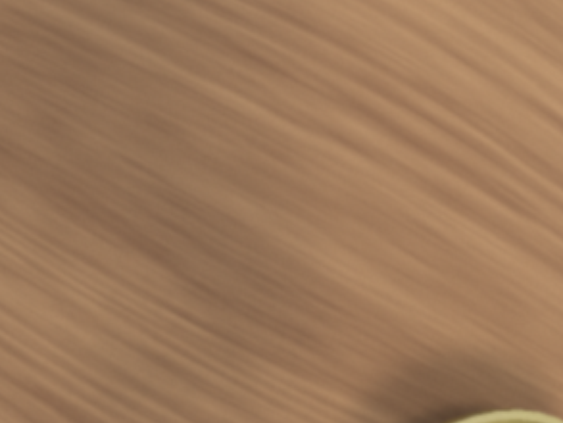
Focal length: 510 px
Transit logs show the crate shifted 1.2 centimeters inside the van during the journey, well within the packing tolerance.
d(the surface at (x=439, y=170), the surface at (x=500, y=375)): 7.6 centimeters.
